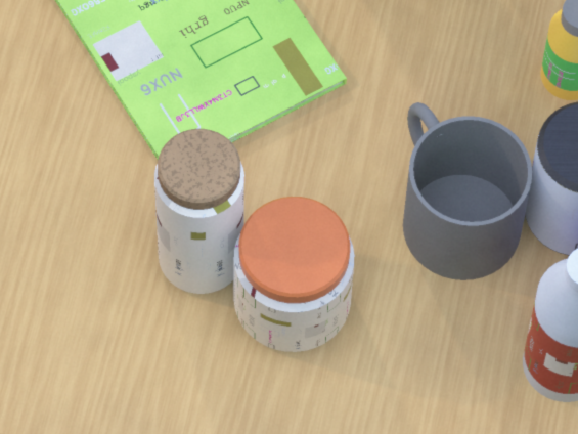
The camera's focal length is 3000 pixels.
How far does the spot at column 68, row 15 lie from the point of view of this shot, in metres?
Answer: 2.27 m
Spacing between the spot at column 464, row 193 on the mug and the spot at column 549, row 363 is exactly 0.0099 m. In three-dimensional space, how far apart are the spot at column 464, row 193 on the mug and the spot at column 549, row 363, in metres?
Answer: That 0.0099 m doesn't fit this picture. I'd estimate 0.18 m.
